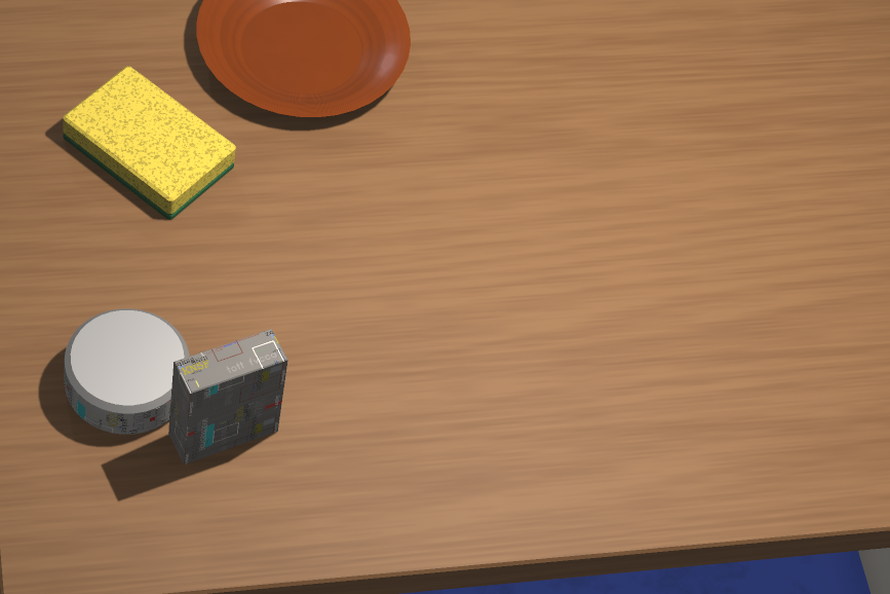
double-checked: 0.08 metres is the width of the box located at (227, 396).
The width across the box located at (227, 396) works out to 0.08 metres.
